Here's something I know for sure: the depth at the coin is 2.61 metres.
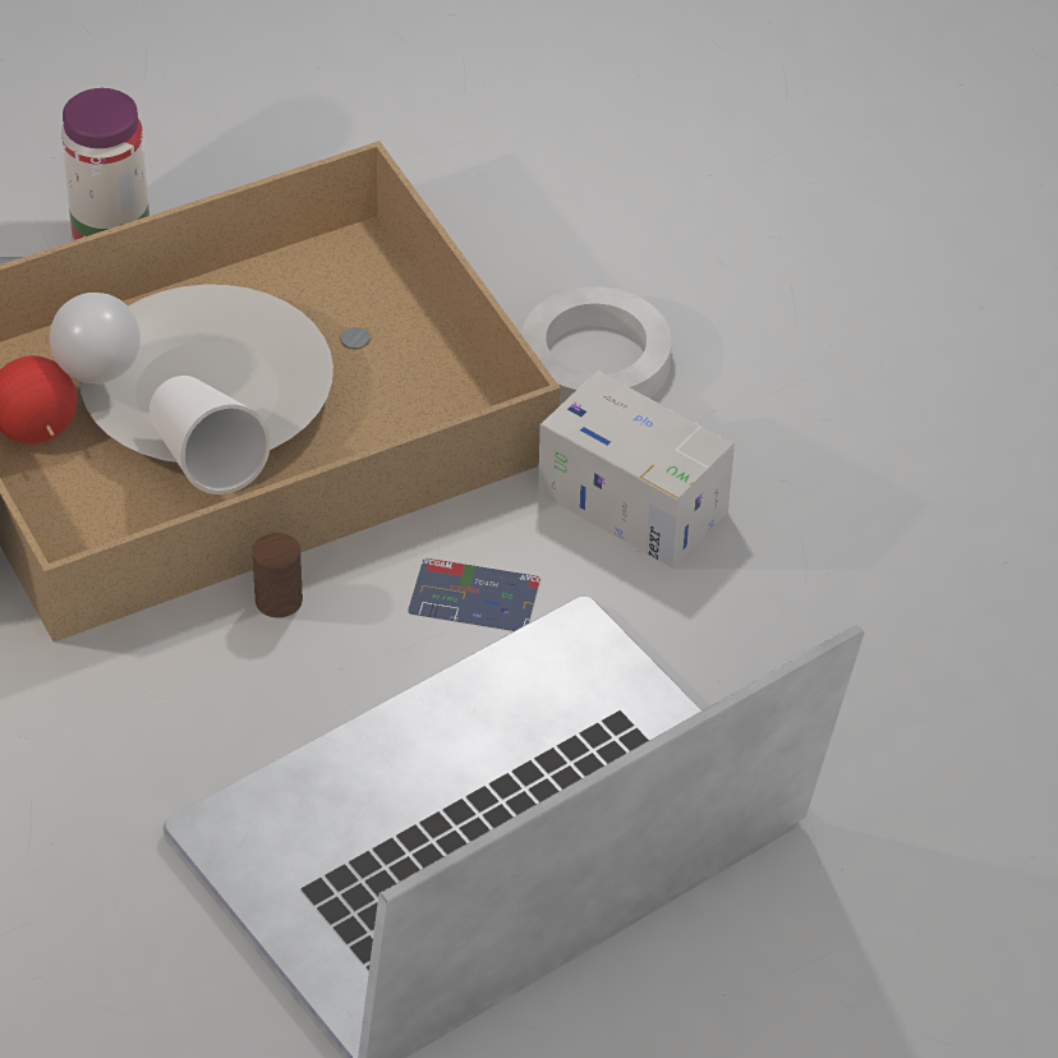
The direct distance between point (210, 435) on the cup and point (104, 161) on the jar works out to 0.24 metres.
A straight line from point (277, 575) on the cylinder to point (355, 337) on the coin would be 0.29 metres long.
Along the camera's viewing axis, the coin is 2.61 metres out.
